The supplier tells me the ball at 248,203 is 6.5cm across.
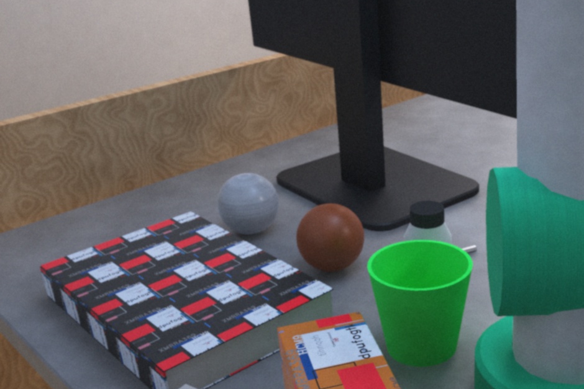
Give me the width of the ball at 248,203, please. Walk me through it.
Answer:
Physical size ≈ 6.5 cm (your figure)
There's nothing to calculate: the width is 6.5 cm.
